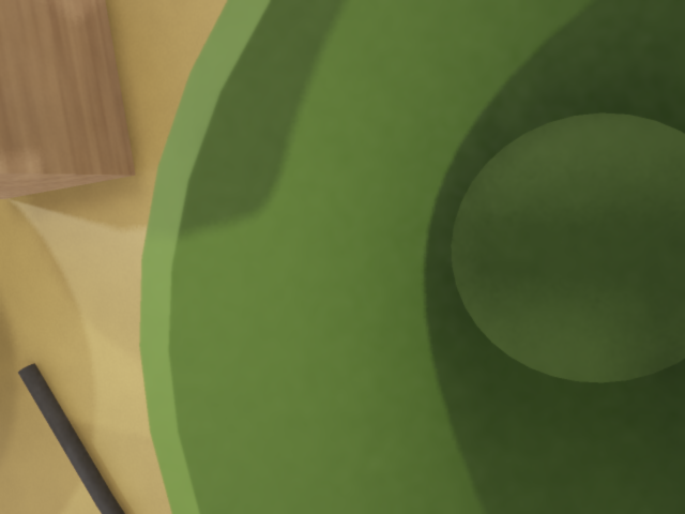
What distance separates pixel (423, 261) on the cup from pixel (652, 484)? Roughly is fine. 5 centimetres
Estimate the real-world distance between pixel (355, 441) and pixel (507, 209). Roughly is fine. 6 centimetres
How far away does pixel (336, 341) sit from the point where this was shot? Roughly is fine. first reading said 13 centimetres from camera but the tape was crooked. 7 centimetres
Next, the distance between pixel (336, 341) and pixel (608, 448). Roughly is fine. 6 centimetres
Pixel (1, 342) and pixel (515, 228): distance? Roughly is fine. 17 centimetres
